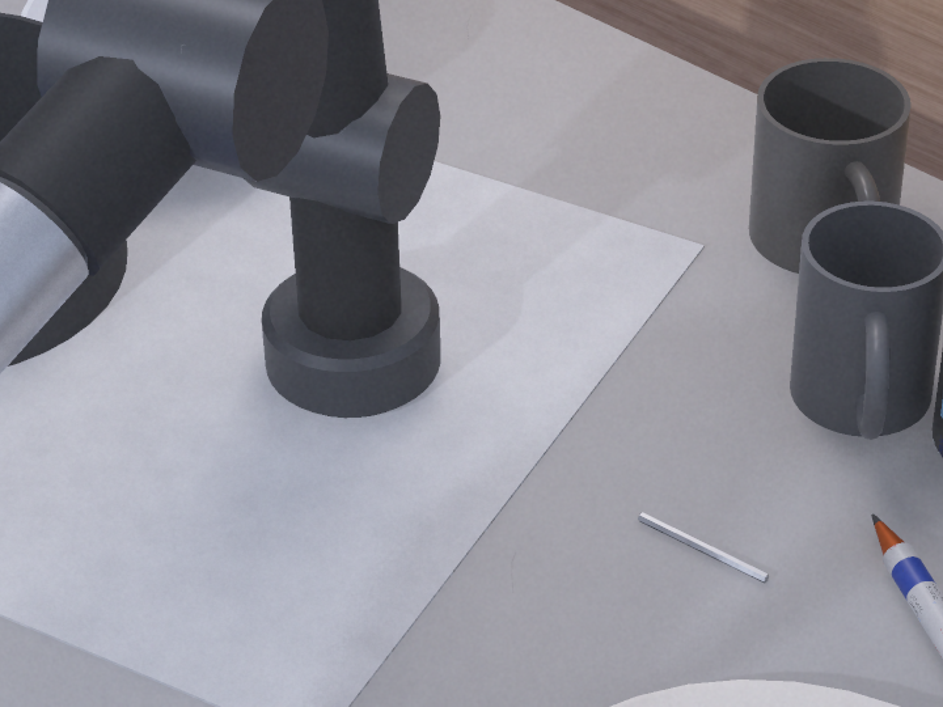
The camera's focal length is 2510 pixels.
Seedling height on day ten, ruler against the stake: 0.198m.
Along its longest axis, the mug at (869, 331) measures 0.106m.
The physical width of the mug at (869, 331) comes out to 0.063m.
